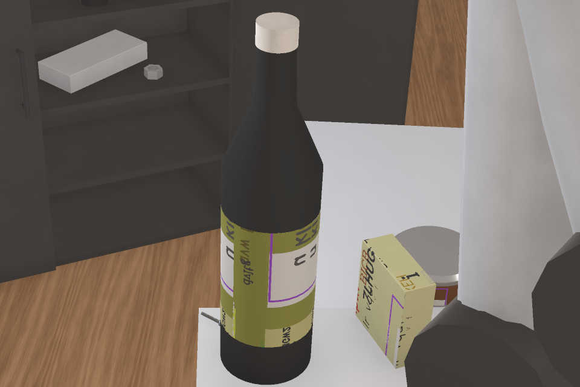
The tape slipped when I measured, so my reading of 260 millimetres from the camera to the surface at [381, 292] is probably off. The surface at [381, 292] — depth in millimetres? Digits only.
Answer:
885
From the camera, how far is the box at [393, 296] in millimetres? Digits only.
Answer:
866
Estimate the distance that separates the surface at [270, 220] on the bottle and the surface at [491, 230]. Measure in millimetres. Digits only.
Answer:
228
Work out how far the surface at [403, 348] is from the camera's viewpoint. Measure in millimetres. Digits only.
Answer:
878
